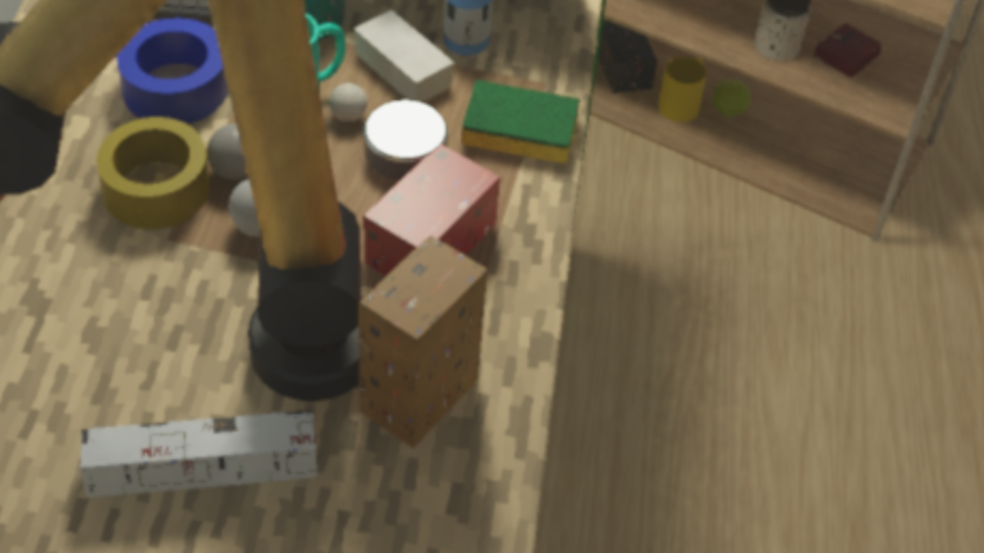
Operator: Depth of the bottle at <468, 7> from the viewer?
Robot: Around 1.64 meters.
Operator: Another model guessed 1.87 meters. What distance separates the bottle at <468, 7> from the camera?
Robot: Its depth is about 1.64 meters.
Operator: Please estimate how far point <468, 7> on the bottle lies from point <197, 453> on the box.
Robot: 0.59 meters
